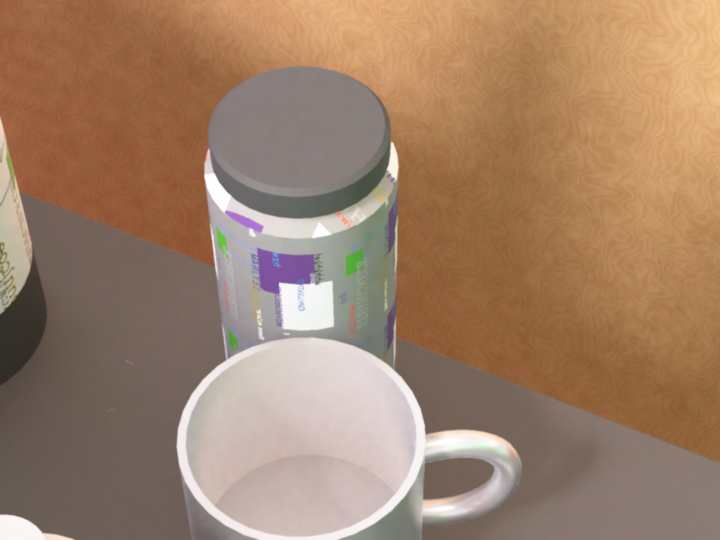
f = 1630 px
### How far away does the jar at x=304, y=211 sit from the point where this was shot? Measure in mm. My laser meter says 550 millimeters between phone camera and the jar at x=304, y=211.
550 millimeters

